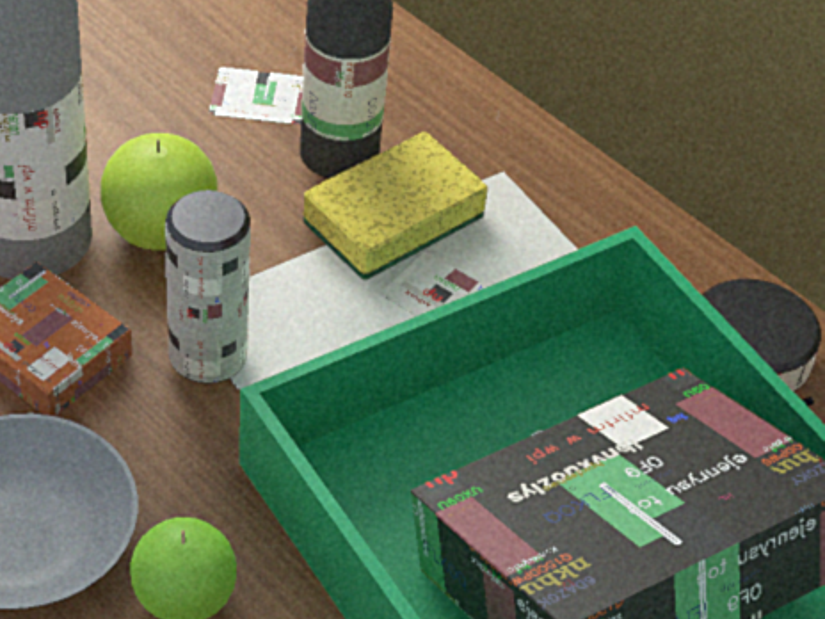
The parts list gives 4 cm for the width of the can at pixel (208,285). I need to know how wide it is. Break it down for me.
True size = 4.0 cm (given)
There's nothing to calculate: the width is 4.0 cm.
